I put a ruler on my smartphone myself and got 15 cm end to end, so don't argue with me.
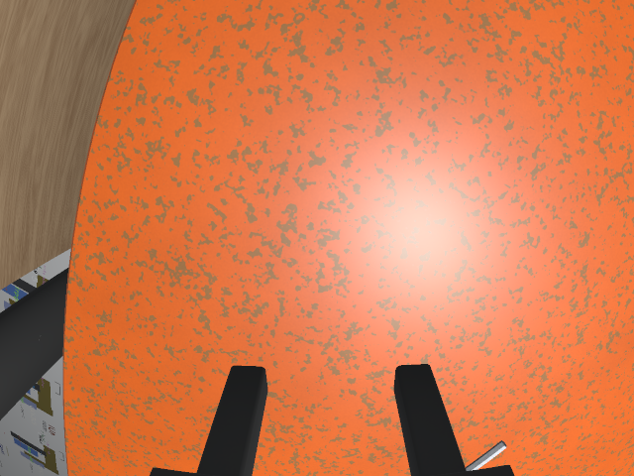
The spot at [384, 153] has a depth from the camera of 12 cm.
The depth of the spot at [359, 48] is 11 cm.
